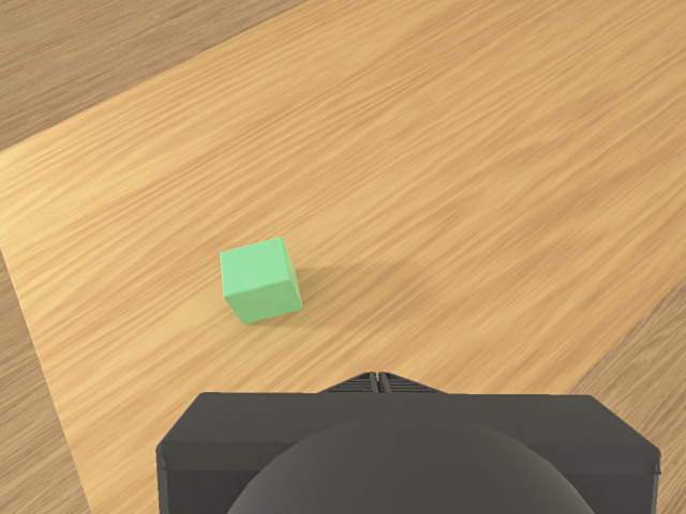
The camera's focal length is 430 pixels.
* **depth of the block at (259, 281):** 376 mm
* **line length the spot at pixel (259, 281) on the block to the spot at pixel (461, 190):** 252 mm
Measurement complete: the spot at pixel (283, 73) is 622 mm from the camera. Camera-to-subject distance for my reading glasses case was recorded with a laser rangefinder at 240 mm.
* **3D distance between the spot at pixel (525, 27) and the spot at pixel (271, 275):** 539 mm
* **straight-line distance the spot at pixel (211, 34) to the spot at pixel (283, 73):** 2137 mm
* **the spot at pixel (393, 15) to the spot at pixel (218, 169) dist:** 390 mm
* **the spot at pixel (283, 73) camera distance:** 622 mm
